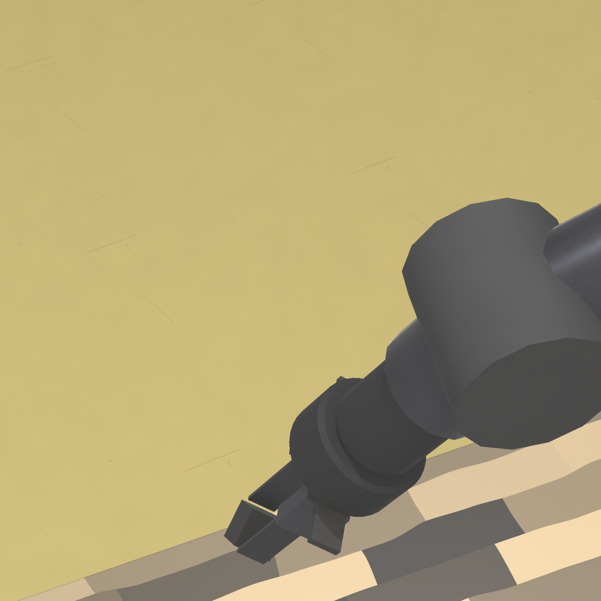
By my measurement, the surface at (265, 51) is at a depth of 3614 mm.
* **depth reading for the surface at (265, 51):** 3614 mm.
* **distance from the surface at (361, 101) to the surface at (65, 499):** 1031 mm.
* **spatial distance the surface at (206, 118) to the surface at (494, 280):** 2310 mm.
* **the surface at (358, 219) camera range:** 3325 mm.
